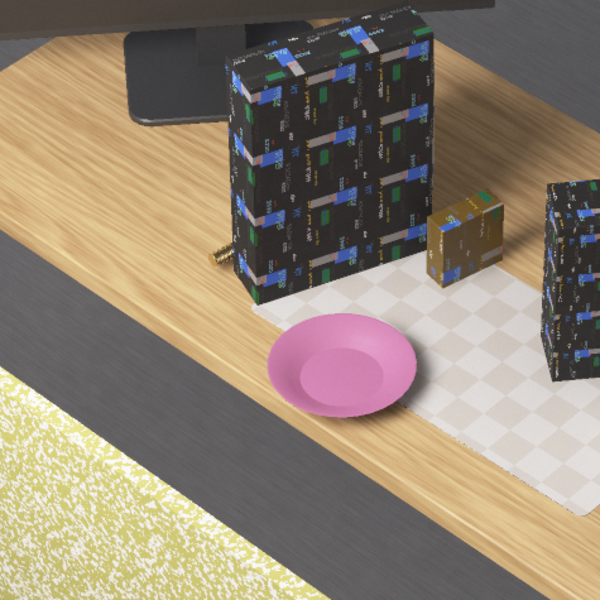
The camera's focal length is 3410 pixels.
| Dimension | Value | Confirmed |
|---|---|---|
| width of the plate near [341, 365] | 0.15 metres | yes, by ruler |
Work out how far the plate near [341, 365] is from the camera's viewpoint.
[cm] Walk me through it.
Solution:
Actual size ≈ 15.0 cm (given)
Edge pixels: (267, 365), (416, 365)
Apparent size = 416 - 267 = 149 px
Depth = focal length * actual size / apparent size = 3410 * 15.0 / 149 = 343.3 cm
